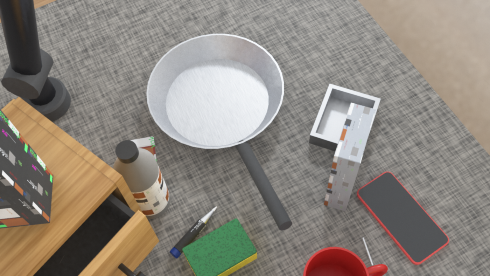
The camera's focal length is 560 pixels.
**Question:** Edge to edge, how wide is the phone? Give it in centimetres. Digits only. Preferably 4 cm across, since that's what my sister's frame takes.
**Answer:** 7.2

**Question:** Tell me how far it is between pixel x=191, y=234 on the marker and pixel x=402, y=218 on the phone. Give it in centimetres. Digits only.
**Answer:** 33.4

